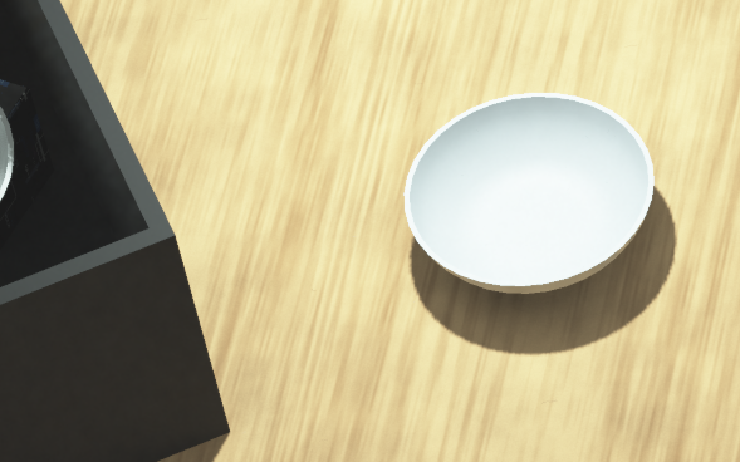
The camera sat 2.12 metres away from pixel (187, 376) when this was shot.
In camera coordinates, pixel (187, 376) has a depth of 2.12 metres.
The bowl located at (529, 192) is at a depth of 2.22 metres.
